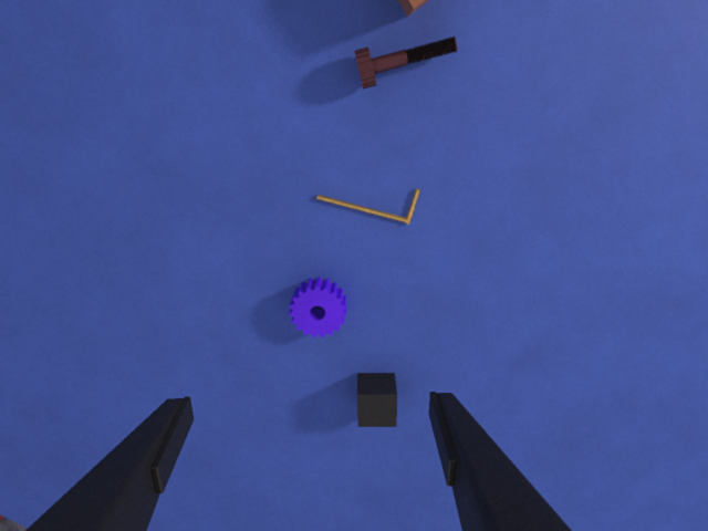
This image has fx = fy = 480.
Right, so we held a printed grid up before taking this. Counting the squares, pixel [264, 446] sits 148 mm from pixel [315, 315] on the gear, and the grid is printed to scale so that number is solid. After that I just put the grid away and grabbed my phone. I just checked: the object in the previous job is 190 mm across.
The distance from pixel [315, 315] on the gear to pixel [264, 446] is 148 mm.
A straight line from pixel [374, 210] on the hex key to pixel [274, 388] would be 177 mm long.
